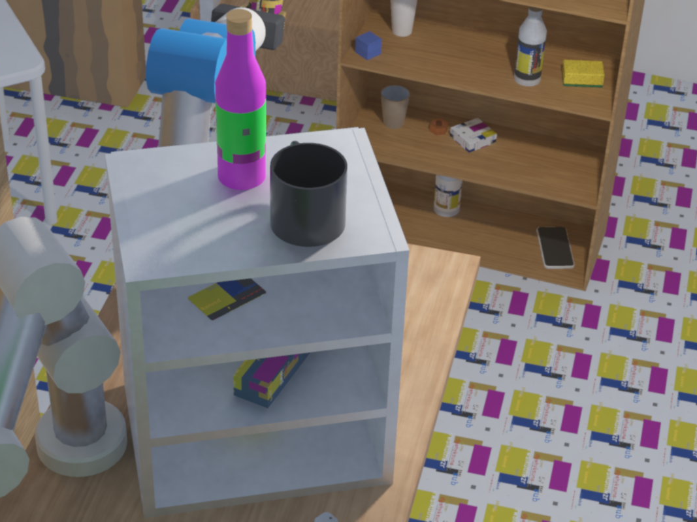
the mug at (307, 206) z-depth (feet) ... 6.2
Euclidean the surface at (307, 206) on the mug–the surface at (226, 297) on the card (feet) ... 0.7
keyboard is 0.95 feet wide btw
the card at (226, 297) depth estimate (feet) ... 6.8
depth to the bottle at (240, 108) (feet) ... 6.3
